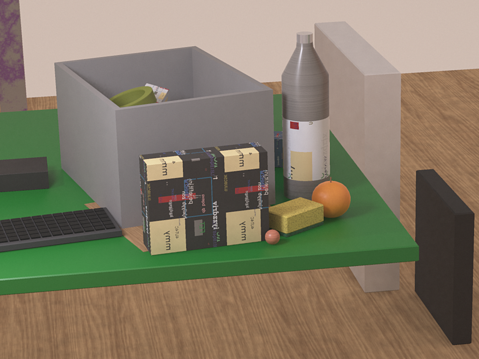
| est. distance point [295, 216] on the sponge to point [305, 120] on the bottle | 0.2 m |
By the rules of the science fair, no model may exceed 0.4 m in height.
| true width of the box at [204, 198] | 0.2 m |
